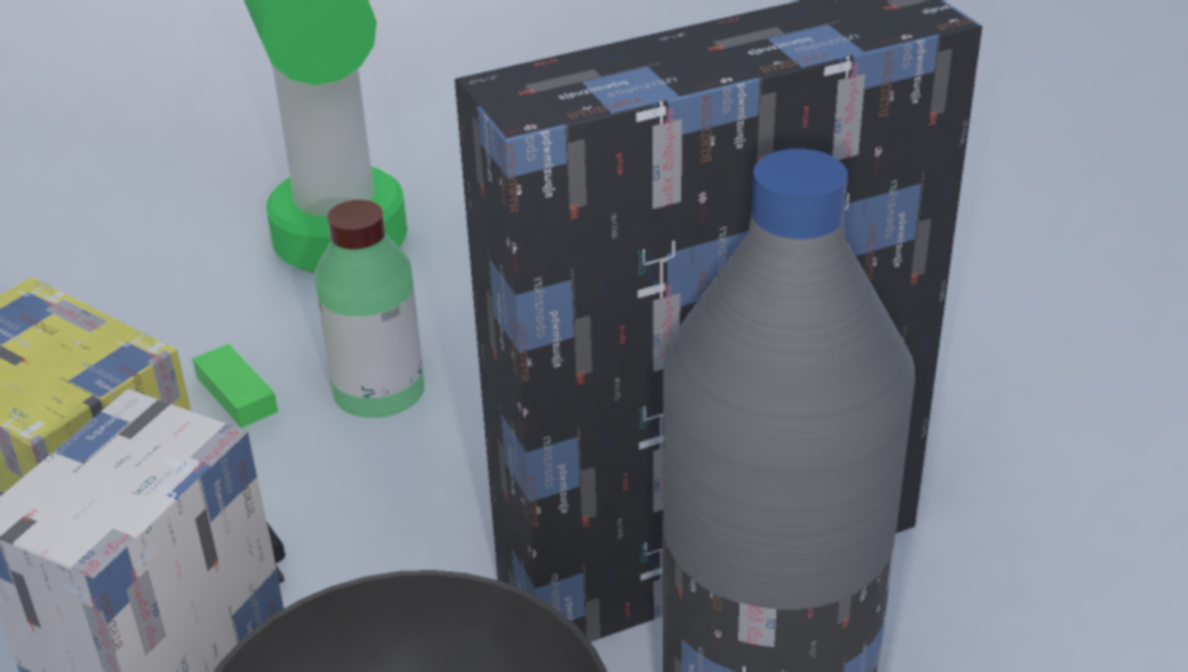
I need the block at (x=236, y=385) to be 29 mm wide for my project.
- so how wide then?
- 27 mm.
